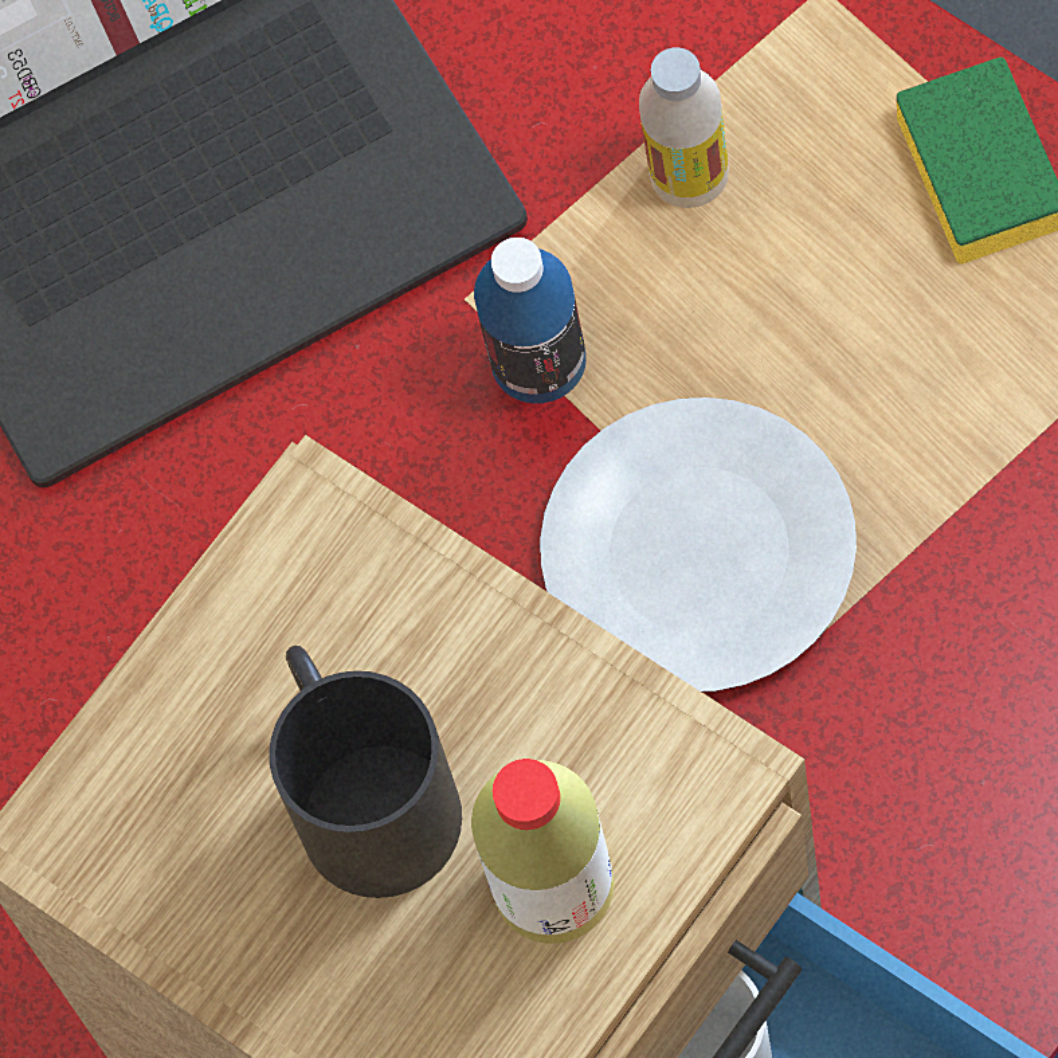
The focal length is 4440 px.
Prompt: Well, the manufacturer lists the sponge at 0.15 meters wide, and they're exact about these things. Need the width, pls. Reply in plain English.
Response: In reality, the sponge is 0.15 meters wide.

